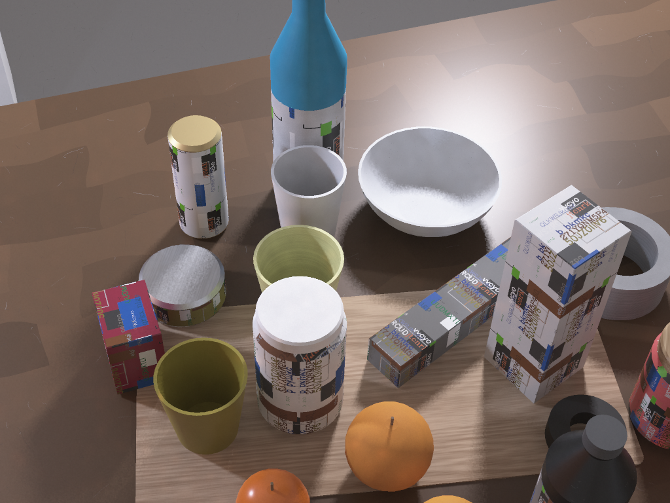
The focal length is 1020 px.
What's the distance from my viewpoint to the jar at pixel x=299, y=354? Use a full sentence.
The distance between the lens and the jar at pixel x=299, y=354 is 83.8 centimeters.
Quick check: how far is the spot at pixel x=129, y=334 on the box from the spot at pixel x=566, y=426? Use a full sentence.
A straight line from the spot at pixel x=129, y=334 on the box to the spot at pixel x=566, y=426 would be 40.2 centimeters long.
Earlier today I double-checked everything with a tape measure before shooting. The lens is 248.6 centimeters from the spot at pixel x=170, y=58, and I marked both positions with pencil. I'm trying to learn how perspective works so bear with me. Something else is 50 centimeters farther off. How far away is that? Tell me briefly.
That comes to 298.6 centimeters.
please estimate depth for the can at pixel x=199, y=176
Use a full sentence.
The range from the camera to the can at pixel x=199, y=176 is 101.5 centimeters.
